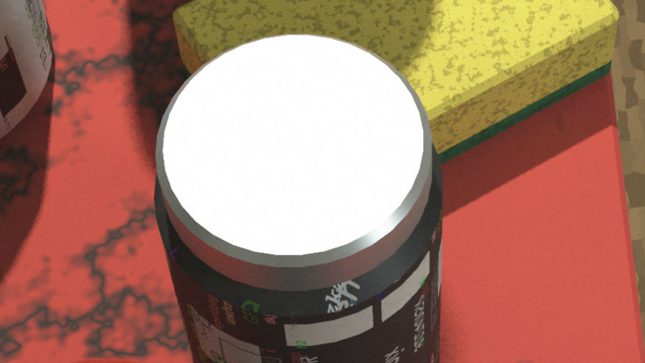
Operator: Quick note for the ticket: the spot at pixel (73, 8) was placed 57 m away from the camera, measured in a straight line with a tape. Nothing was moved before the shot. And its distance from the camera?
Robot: About 57 centimeters, going by the photo. Is 57 m a typo?
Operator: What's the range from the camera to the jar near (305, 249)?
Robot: 37.9 centimeters
